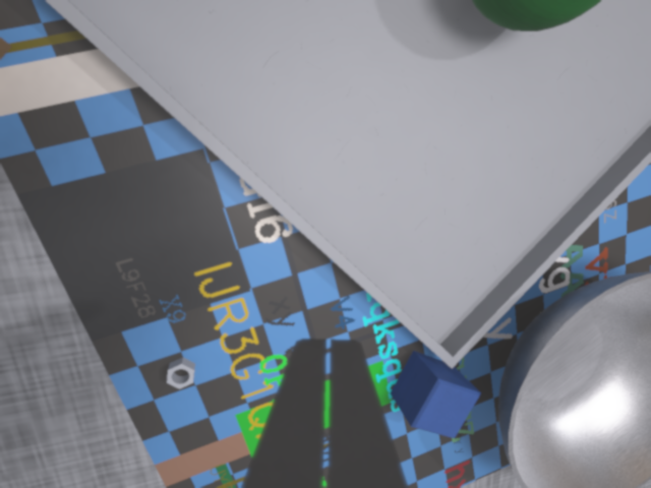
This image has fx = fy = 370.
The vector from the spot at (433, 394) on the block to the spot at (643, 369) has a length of 18 cm.
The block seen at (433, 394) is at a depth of 20.3 cm.
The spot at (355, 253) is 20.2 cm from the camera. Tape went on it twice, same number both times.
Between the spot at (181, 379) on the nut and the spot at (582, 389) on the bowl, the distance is 28.1 cm.
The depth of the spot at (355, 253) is 20.2 cm.
